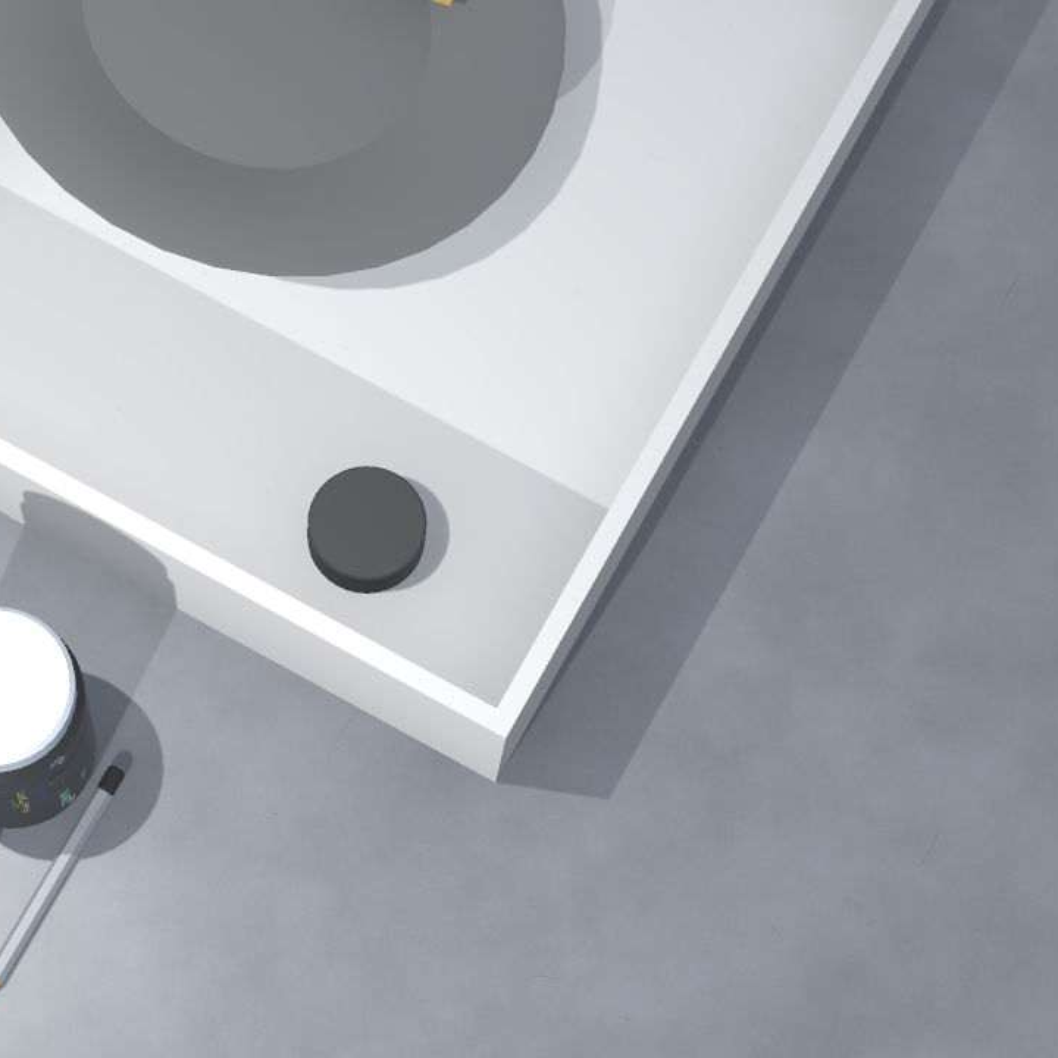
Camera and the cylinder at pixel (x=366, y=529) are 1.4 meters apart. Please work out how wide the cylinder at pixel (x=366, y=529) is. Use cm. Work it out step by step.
Distance ≈ 140.0 cm, as given
Edge pixels: (307, 529), (425, 529)
Size in the image = 425 - 307 = 118 px
Focal length ≈ 3640 px
Physical size = distance × size in the image / focal length = 140.0 × 118 / 3640 = 4.5 cm
